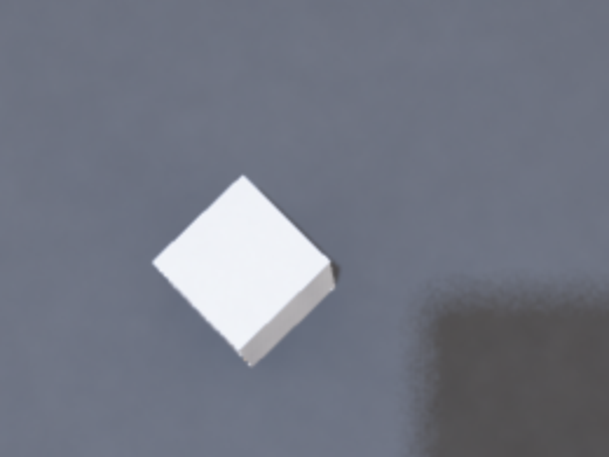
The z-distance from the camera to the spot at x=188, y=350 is 0.378 meters.
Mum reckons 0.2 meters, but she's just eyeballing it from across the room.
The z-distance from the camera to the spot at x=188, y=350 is 0.378 meters.
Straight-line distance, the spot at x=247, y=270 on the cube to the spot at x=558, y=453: 0.102 meters.
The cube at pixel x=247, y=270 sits 0.348 meters from the camera.
